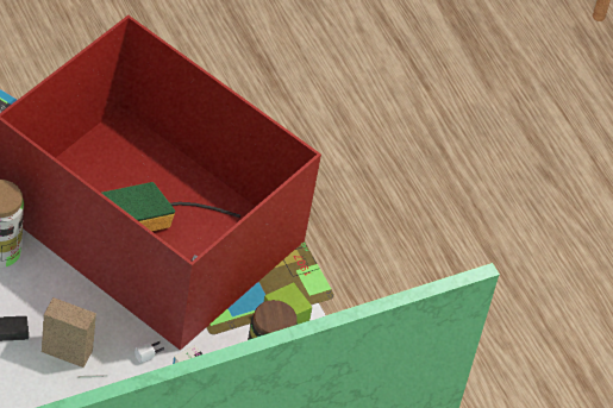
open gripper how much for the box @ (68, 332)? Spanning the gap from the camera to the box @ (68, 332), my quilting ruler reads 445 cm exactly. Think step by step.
Distance from the camera = 445.0 cm, as given
Edge pixels: (43, 323), (93, 341)
Apparent span = √((93 - 43)² + (341 - 323)²) = 53 px
Focal length ≈ 2560 px
Actual span = distance from the camera × apparent span / focal length = 445.0 × 53 / 2560 = 9.2 cm
